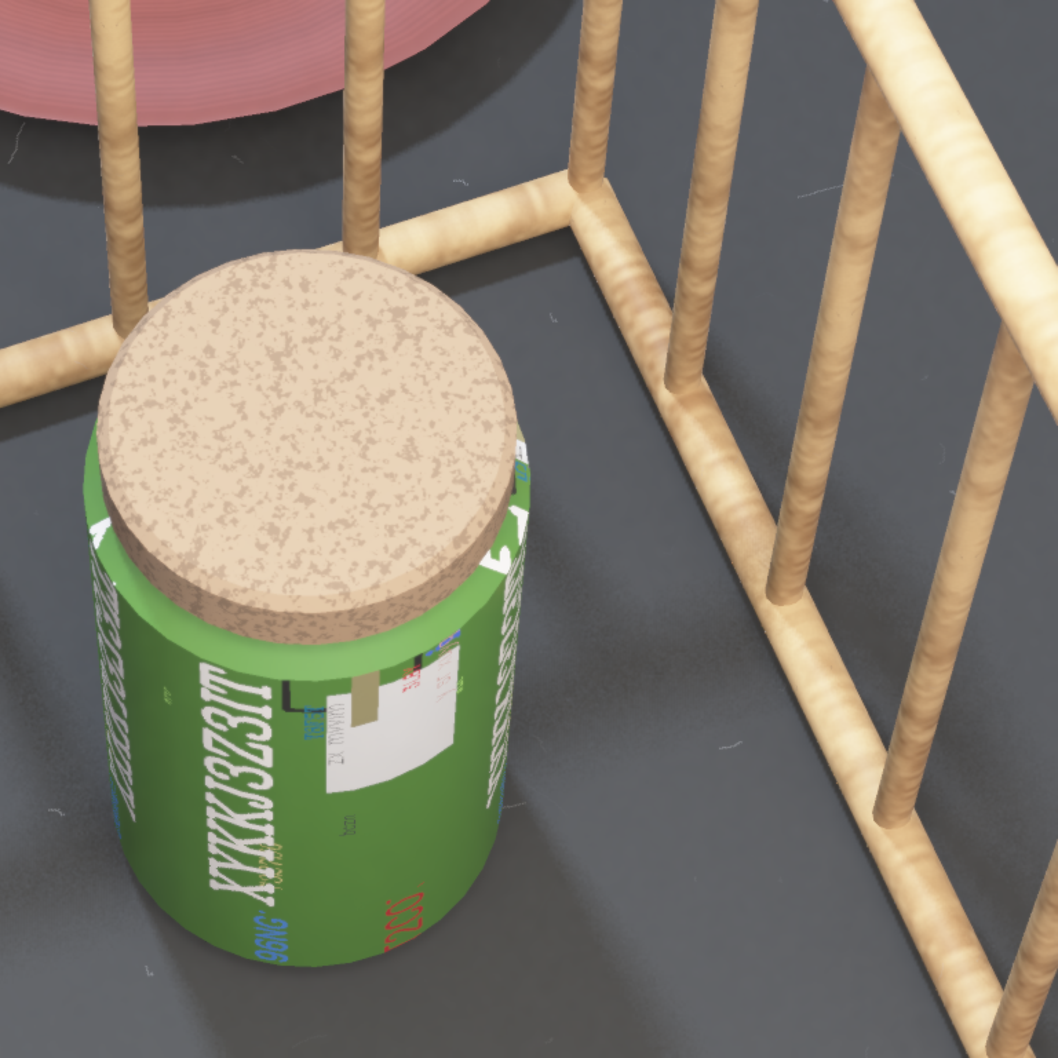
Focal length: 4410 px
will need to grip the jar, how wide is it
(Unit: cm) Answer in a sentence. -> The jar has a width of 7.3 cm.
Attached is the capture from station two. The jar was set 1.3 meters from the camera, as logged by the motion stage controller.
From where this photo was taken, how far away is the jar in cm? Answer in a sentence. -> The depth at the jar is 130 cm.
